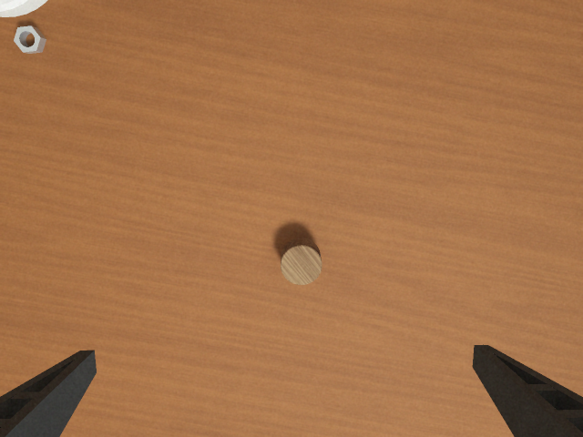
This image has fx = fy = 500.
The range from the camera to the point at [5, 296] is 378 mm.
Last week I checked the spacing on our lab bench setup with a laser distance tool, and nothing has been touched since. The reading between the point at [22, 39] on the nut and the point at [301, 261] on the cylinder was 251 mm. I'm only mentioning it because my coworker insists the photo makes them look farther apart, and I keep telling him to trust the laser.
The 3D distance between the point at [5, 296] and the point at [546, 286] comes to 425 mm.
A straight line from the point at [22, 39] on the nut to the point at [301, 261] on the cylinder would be 251 mm long.
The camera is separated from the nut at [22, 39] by 347 mm.
